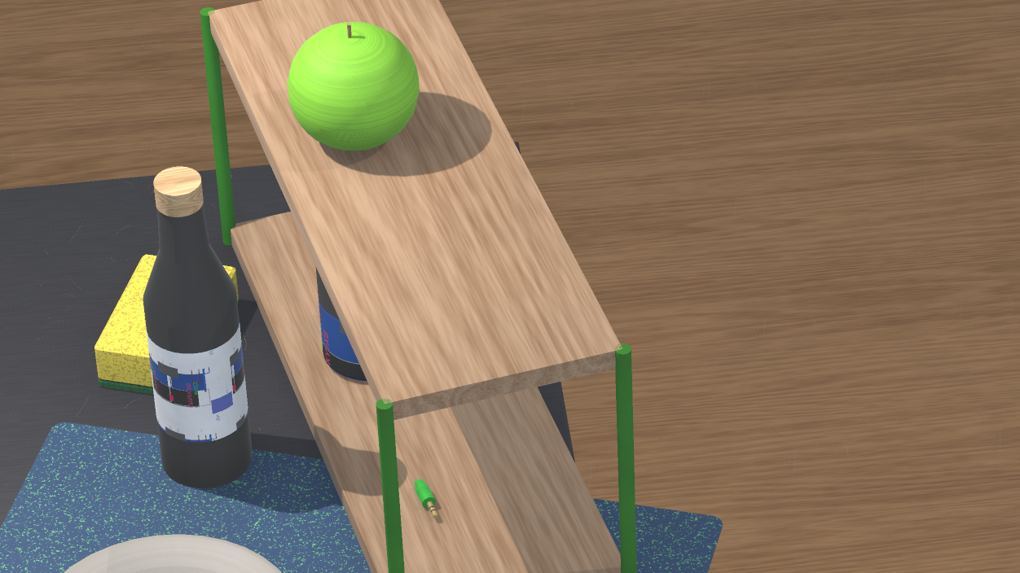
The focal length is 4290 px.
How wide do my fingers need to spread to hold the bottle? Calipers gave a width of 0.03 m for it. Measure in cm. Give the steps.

Physical size = 3.0 cm (your figure)
Answer: 3.0 cm
